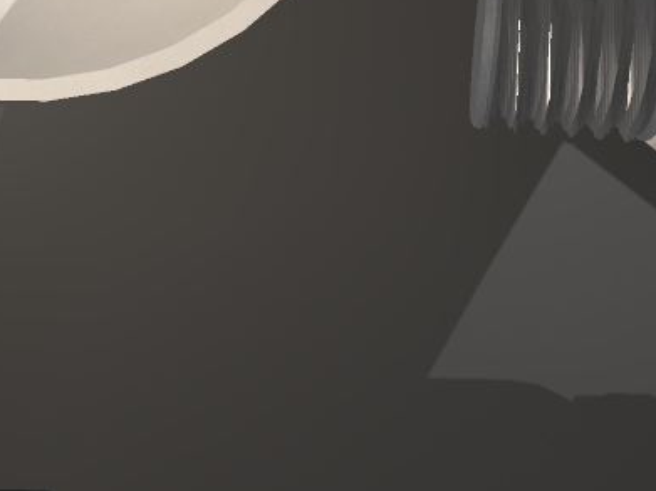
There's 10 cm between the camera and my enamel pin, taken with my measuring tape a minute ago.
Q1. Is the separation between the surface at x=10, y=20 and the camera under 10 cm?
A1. nope

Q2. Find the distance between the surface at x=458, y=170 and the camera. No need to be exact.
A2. 16 cm

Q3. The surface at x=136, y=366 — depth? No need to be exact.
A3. 17 cm

